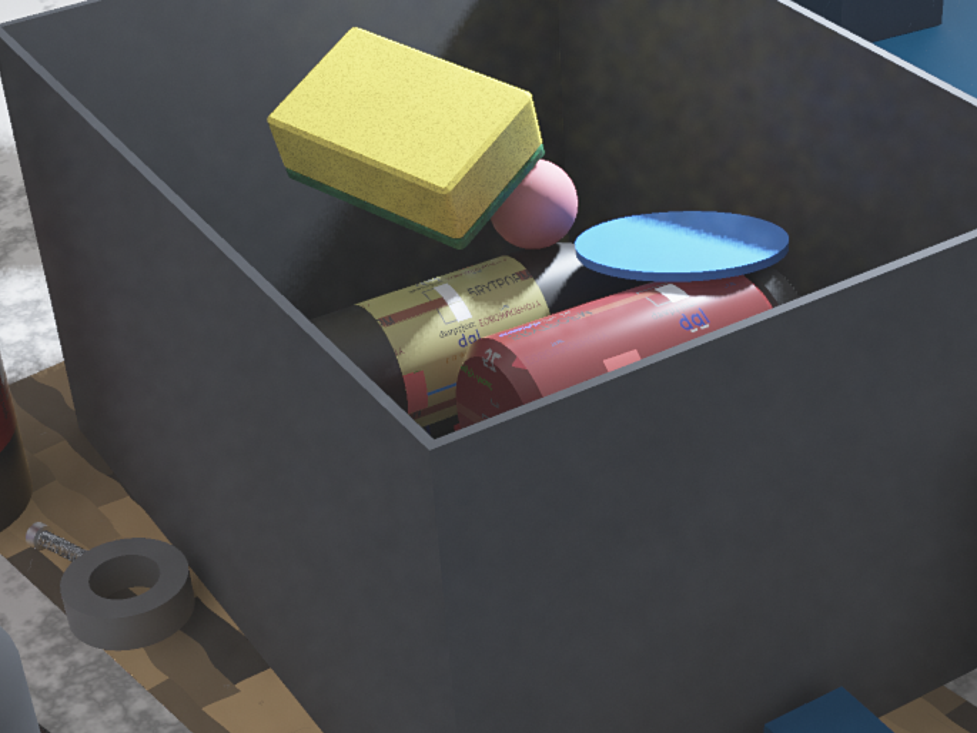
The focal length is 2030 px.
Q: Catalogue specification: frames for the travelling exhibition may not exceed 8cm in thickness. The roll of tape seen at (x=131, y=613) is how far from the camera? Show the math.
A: Physical size ≈ 5.6 cm
Endpoints: (65, 606), (191, 581)
Apparent size = √((191 − 65)² + (606 − 581)²) = 128 px
Depth = focal length × physical size ÷ apparent size = 2030 × 5.6 ÷ 128 = 88.8 cm
